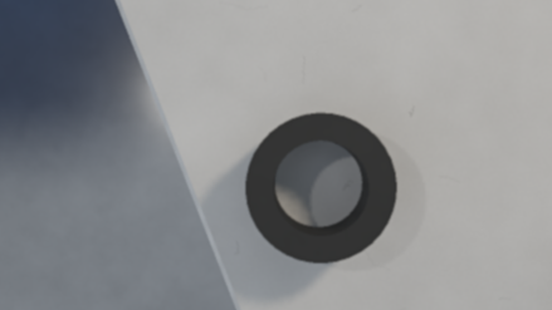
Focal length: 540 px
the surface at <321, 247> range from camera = 18 cm.
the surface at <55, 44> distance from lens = 93 cm.
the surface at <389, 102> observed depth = 20 cm.
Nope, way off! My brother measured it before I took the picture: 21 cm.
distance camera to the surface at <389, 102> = 21 cm.
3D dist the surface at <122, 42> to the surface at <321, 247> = 89 cm.
